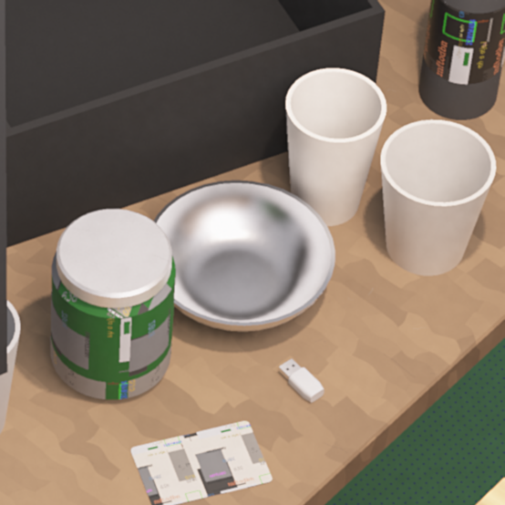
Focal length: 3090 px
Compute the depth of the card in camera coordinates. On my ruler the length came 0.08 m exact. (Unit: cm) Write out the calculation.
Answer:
True size ≈ 8.0 cm (given)
Endpoints: (141, 479), (260, 450)
Apparent size = √((260 - 141)² + (479 - 450)²) = 122 px
Depth = focal length · true size / apparent size = 3090 · 8.0 / 122 = 202.6 cm
